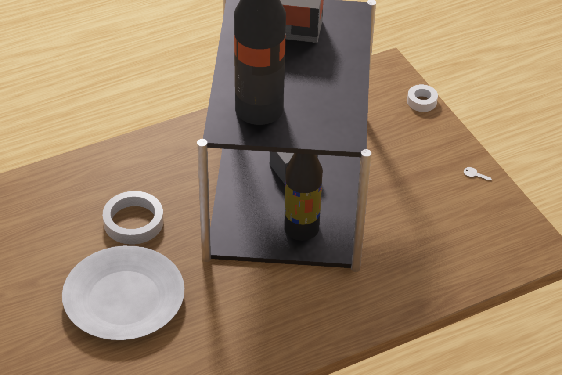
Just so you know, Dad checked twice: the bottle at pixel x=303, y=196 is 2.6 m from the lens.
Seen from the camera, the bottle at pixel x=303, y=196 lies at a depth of 2.6 m.
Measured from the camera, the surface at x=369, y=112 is 3 m away.
